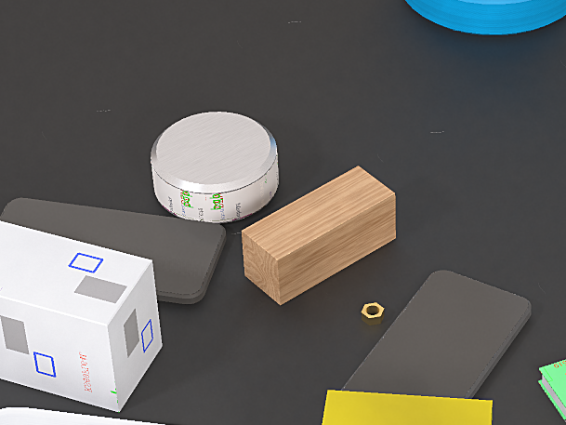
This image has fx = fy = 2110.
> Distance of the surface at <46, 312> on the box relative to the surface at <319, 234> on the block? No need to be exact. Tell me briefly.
Roughly 0.2 m.
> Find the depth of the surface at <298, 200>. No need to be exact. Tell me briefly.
Somewhere near 1.4 m.
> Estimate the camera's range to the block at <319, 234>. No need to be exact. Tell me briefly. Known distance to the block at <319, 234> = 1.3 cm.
It looks closer to 1.3 m, so I'd double-check that 1.3 cm.
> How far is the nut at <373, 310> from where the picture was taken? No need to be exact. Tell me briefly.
About 1.3 m from the camera.
